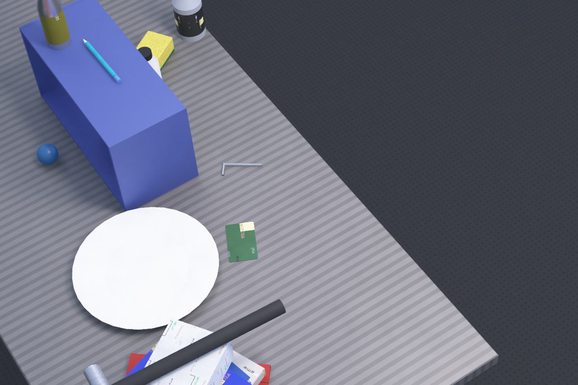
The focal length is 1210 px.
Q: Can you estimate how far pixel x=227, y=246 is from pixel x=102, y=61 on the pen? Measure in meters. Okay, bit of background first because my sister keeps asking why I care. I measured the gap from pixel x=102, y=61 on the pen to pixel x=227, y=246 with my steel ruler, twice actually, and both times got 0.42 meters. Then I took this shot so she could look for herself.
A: 0.42 meters
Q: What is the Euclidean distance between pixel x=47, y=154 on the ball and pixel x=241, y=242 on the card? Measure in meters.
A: 0.43 meters
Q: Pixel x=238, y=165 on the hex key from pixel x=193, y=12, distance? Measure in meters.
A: 0.37 meters
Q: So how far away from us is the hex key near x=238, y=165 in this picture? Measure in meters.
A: 2.36 meters
